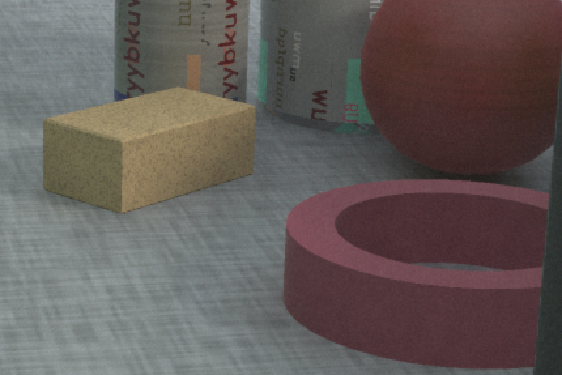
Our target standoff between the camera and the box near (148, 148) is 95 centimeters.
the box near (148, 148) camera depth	65 centimeters
